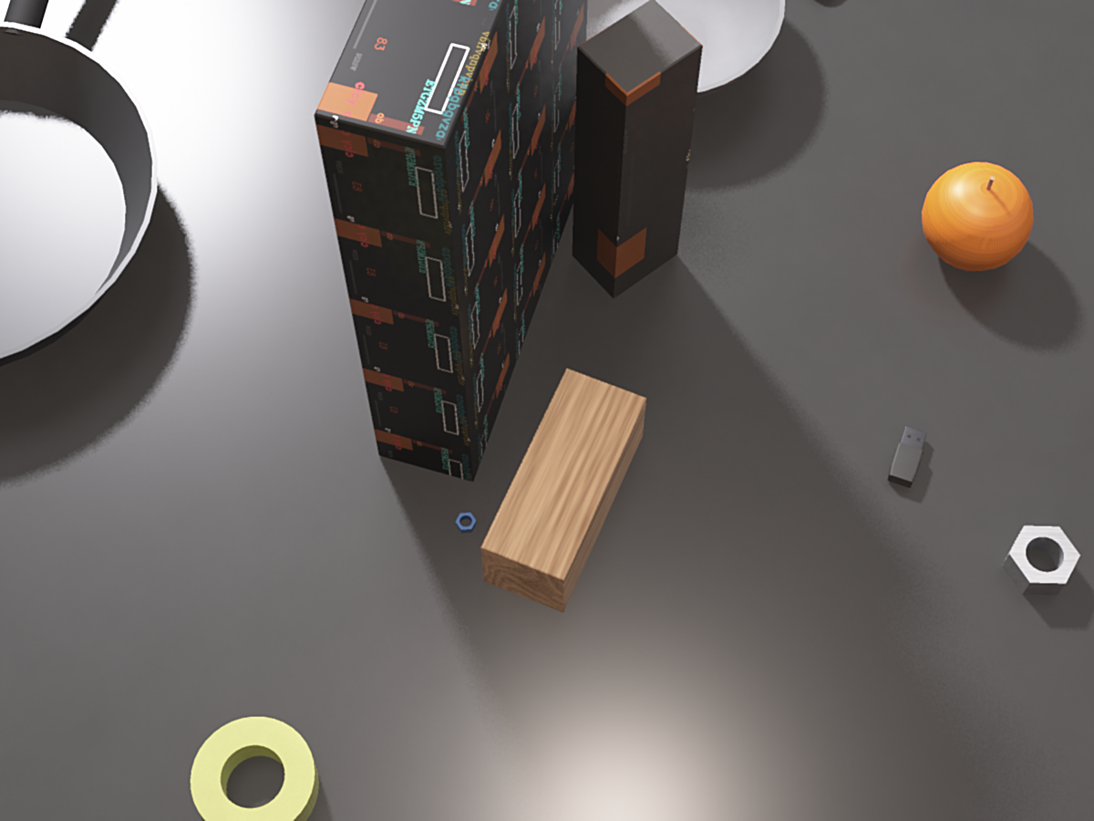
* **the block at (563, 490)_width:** 5.3 cm
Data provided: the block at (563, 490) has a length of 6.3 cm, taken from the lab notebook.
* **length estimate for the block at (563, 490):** 6.3 cm
